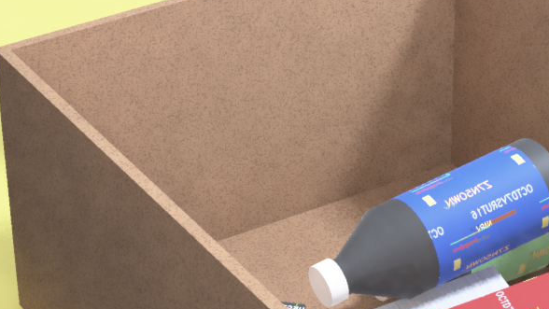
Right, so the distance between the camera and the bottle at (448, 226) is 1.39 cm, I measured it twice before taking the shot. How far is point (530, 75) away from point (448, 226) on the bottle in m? approximately 0.24 meters
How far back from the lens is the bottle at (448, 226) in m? I think there's been a mix-up: it looks like 1.39 meters, not 1.39 cm.
